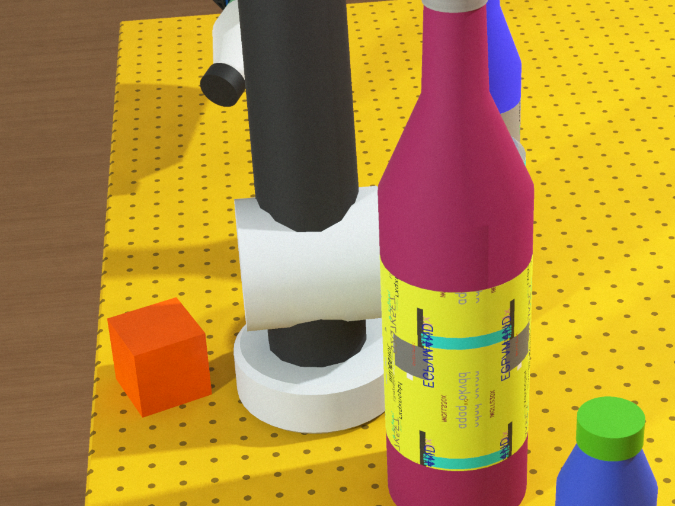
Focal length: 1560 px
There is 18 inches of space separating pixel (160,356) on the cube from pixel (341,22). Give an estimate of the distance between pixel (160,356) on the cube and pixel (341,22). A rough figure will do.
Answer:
18 inches
